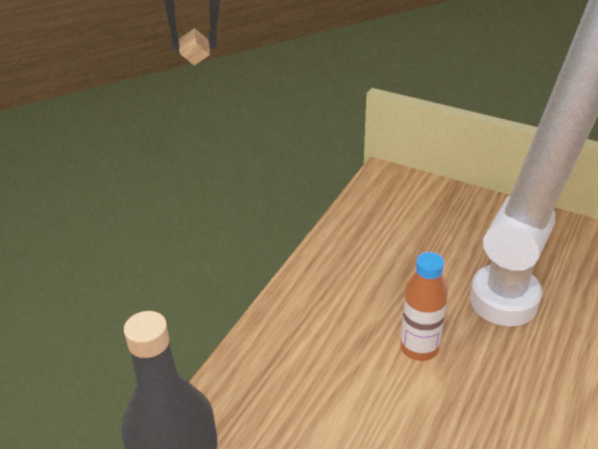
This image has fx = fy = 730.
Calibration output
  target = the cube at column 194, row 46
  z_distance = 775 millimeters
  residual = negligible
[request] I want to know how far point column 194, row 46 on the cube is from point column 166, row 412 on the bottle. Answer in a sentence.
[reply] It comes to 442 millimeters.
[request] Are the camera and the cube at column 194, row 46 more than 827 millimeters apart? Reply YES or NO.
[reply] NO
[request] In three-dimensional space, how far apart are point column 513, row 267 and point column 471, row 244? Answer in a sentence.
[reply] I get 148 millimeters.
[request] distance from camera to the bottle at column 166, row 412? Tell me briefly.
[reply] 459 millimeters.
